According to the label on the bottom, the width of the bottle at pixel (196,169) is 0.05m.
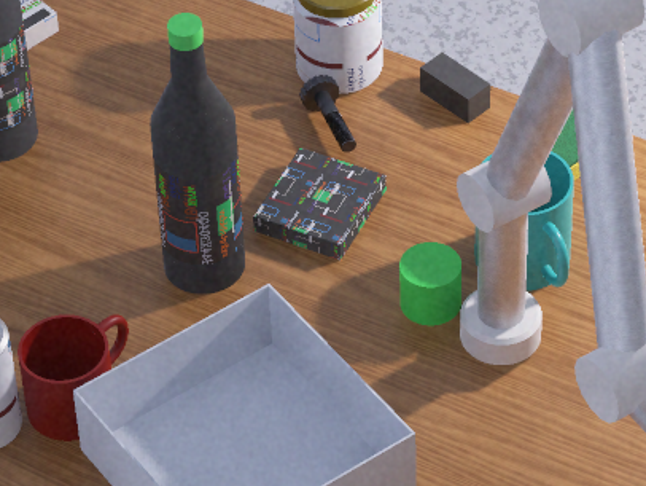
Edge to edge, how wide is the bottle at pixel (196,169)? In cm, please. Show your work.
Real size = 5.0 cm (your figure)
No estimate is needed, so the answer is 5.0 cm.
